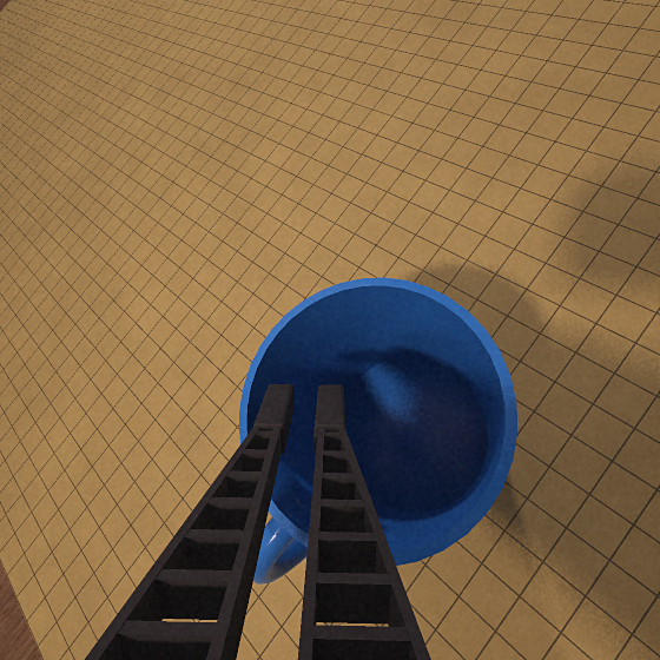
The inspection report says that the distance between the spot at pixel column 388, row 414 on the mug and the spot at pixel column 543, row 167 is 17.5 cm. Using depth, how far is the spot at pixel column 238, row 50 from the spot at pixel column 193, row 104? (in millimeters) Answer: 70 millimetres
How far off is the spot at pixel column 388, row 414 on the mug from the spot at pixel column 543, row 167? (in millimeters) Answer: 175 millimetres
